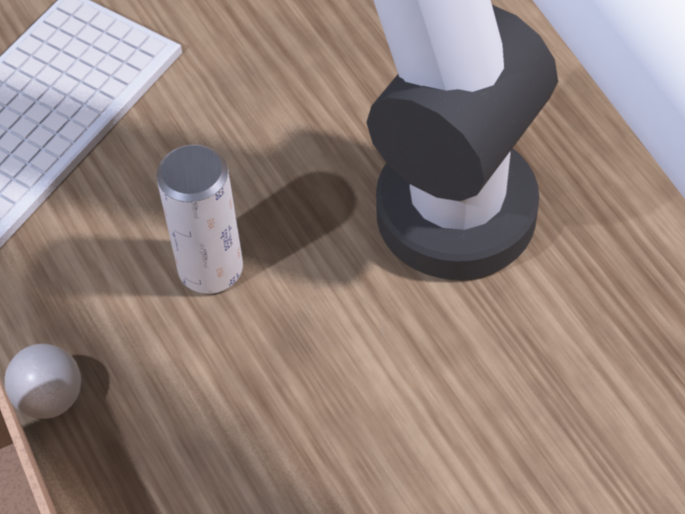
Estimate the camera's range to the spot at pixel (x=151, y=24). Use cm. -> About 134 cm
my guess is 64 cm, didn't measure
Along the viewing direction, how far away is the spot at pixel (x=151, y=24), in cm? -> About 134 cm
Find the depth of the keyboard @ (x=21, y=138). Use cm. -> About 125.2 cm
